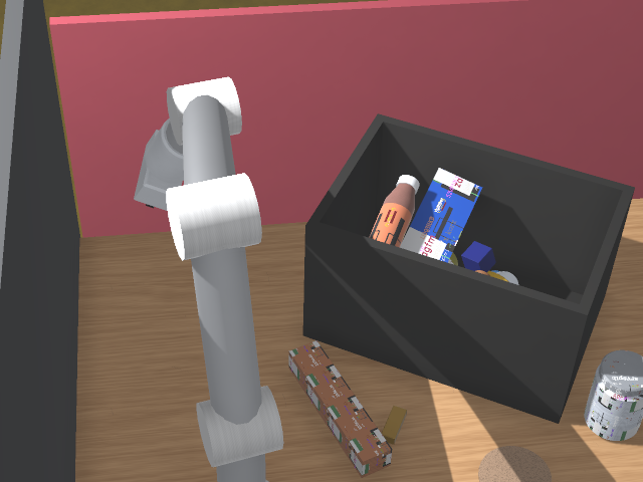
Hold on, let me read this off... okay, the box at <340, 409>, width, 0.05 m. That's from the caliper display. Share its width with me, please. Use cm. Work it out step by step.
Real size = 5.0 cm, as given
No estimate is needed, so the answer is 5.0 cm.
